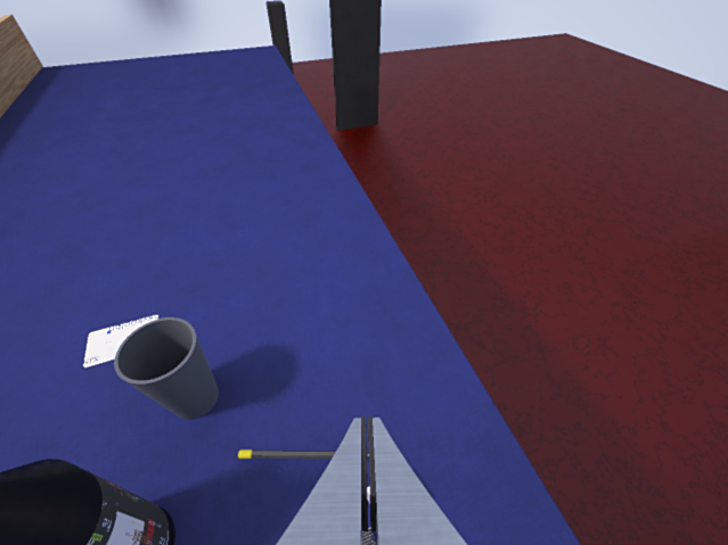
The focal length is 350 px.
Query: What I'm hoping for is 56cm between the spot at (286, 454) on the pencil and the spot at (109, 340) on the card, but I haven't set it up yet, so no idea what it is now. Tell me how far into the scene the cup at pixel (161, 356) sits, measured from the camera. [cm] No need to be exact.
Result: 38cm.
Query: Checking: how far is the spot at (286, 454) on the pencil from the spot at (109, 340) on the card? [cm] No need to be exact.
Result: 29cm.
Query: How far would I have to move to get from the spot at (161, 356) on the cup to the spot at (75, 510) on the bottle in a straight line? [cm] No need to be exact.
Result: 18cm.
